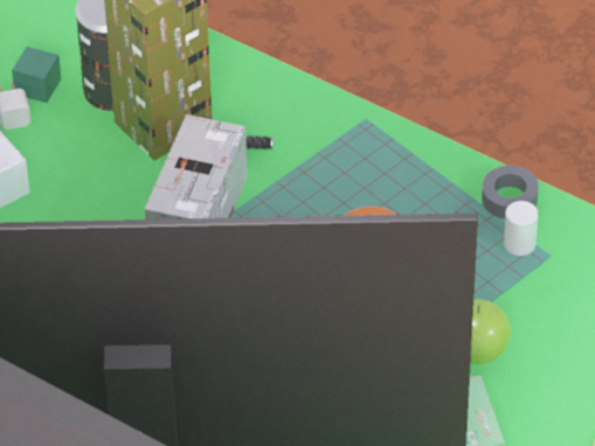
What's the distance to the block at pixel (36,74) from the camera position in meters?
3.04 metres.
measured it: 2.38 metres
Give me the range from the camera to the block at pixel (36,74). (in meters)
2.38 metres.
